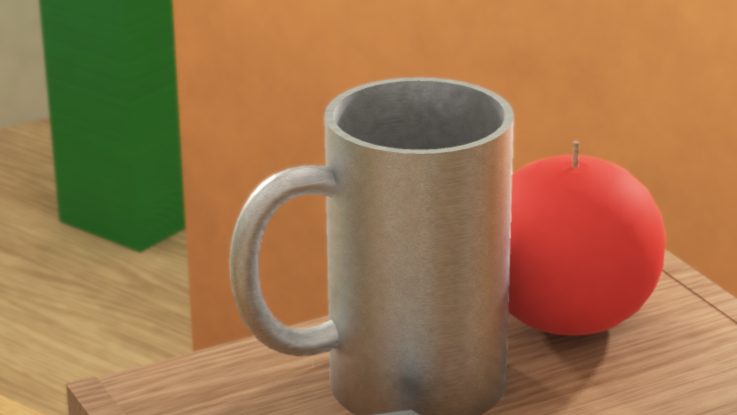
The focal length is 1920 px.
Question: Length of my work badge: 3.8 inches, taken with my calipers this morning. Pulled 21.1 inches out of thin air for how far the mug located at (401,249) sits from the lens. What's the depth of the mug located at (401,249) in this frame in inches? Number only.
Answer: 25.5

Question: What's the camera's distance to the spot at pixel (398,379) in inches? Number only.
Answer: 26.4

